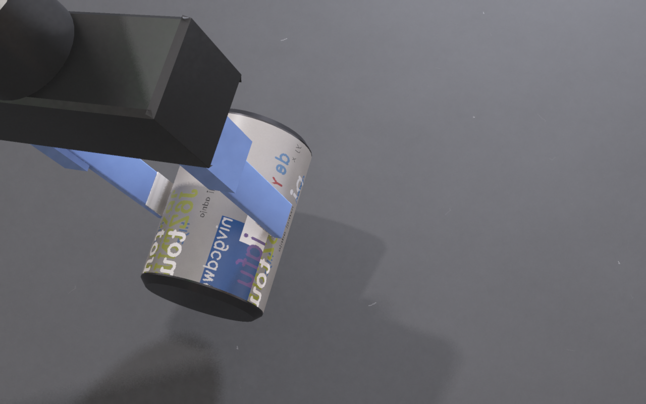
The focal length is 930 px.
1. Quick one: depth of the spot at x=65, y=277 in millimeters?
The camera is 626 millimeters from the spot at x=65, y=277.
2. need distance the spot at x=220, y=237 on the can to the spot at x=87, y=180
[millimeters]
About 207 millimeters apart.
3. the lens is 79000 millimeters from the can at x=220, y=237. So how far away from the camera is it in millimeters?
That 79000 millimeters doesn't fit this picture. I'd estimate 511 millimeters.
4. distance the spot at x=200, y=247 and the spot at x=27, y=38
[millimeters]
Just about 180 millimeters.
